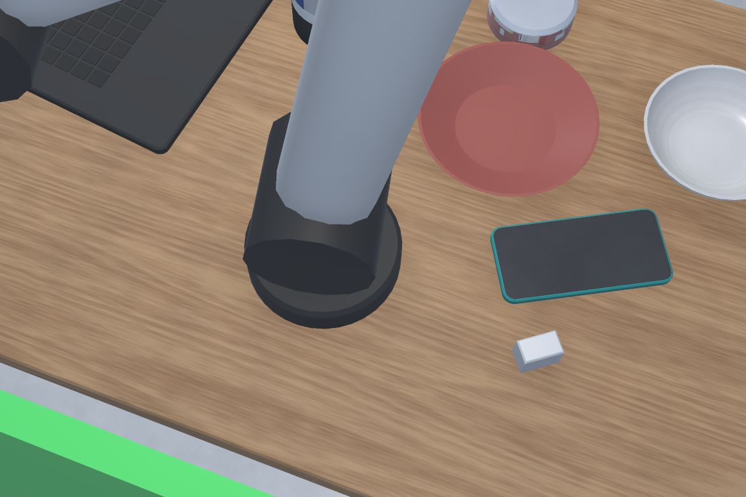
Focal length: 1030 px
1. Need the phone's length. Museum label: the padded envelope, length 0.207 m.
Around 0.152 m
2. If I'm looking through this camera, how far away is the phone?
Around 0.914 m
